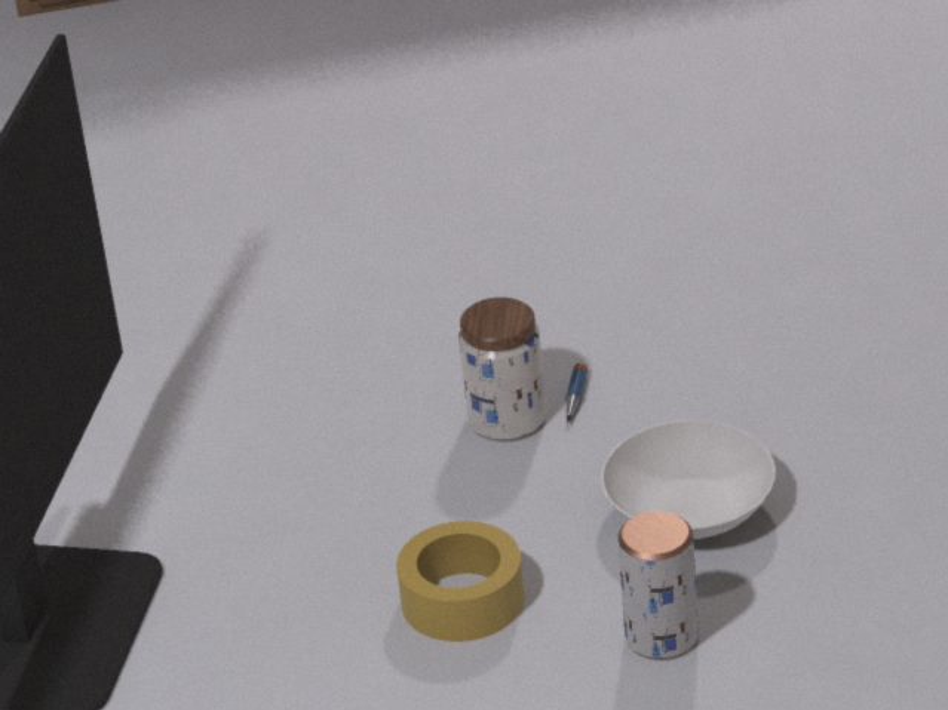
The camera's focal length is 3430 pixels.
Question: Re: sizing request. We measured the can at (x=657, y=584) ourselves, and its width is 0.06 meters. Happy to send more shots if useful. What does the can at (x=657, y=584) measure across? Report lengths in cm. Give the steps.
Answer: Actual size: about 6.0 cm, as given
No estimate is needed, so the answer is 6.0 cm.
